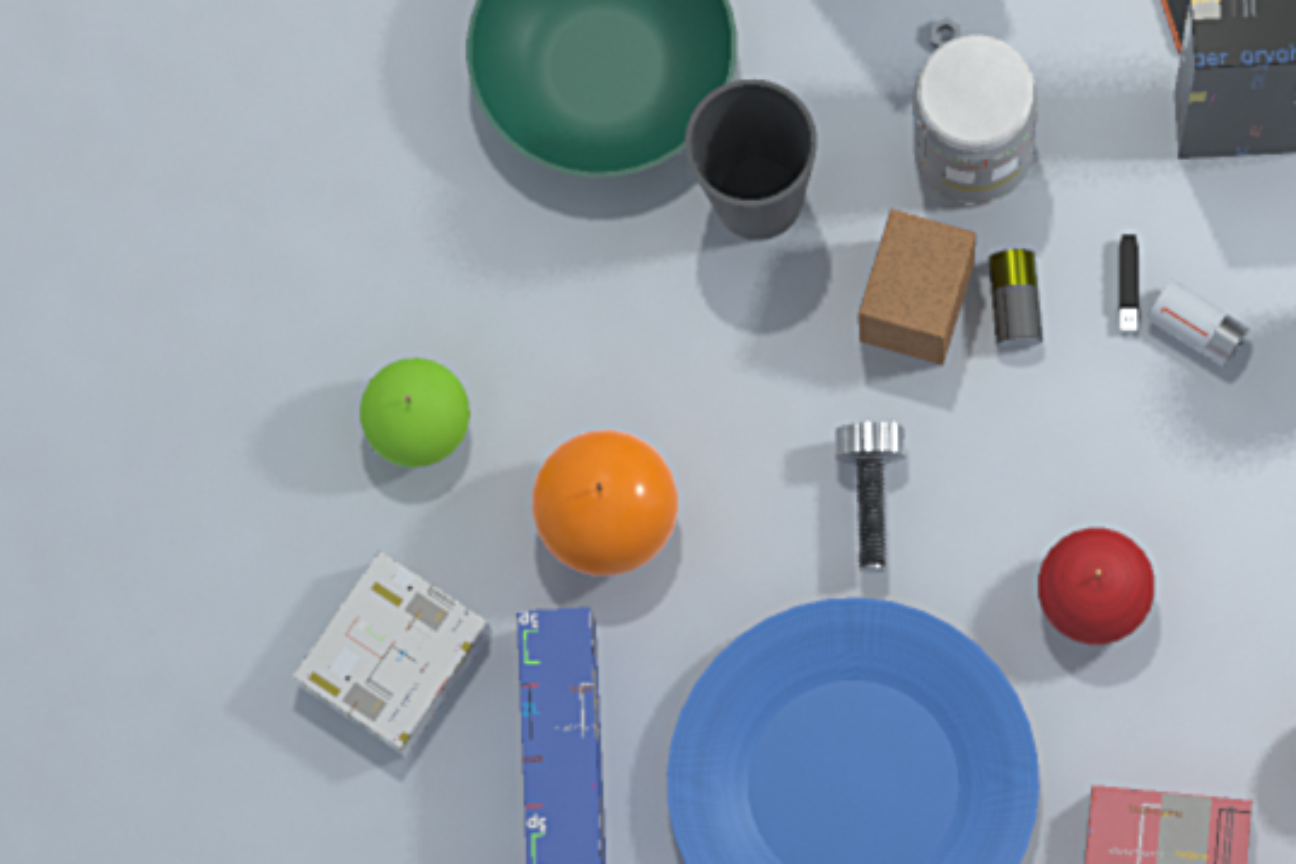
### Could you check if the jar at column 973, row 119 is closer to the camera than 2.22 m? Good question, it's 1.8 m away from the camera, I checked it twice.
Yes

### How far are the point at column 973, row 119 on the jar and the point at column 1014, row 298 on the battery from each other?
0.09 m

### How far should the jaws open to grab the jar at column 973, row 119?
0.05 m

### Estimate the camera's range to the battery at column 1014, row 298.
1.85 m

